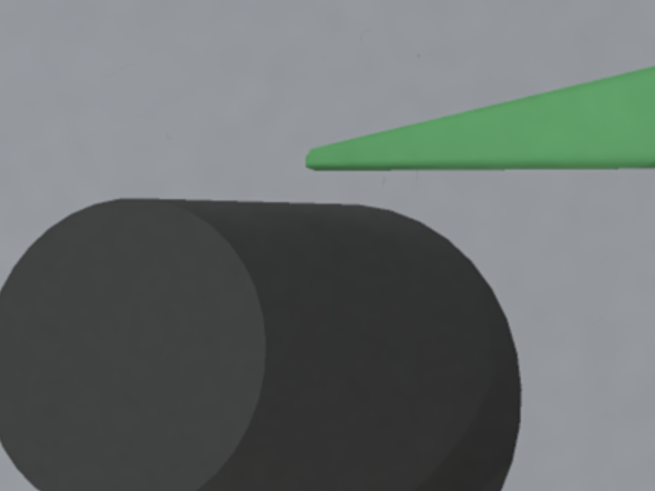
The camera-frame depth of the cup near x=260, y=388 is 64 cm.
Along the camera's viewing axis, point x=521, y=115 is 68 cm out.
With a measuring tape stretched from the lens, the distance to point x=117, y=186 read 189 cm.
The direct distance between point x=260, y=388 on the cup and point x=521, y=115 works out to 7 cm.
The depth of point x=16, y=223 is 187 cm.
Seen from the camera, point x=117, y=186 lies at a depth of 189 cm.
